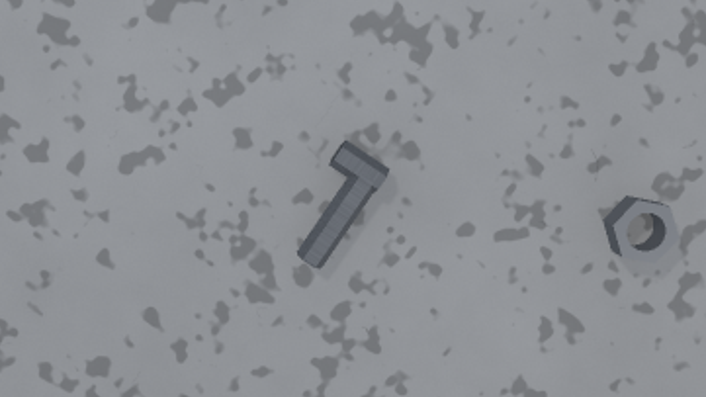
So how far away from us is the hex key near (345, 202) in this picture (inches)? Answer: Around 12.5 inches.
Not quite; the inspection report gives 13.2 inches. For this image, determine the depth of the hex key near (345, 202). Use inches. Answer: 13.2 inches.
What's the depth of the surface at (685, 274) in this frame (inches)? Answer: Around 14.1 inches.
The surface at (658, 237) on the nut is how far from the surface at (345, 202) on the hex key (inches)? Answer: Around 4.3 inches.
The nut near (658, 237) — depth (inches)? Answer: Around 13.8 inches.
